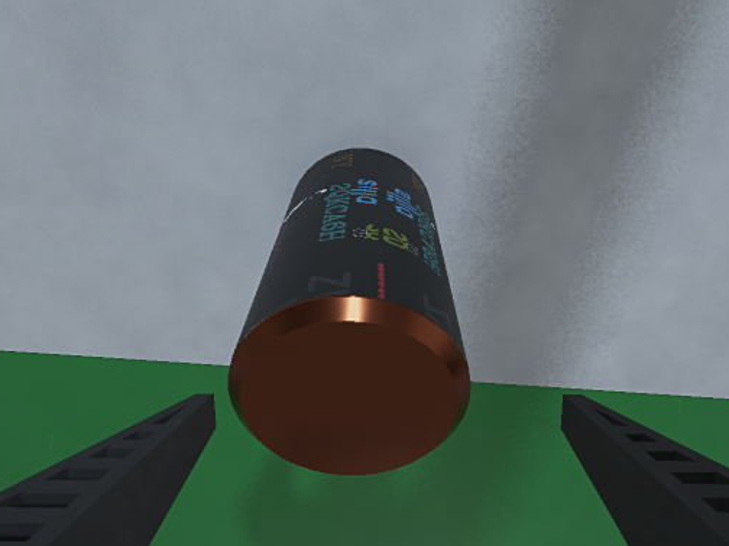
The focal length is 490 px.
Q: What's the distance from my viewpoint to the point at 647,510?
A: About 0.085 meters
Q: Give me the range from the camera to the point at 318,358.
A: About 0.122 meters
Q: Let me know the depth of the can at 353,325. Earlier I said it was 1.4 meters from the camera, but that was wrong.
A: About 0.116 meters
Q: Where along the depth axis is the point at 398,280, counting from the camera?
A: About 0.127 meters
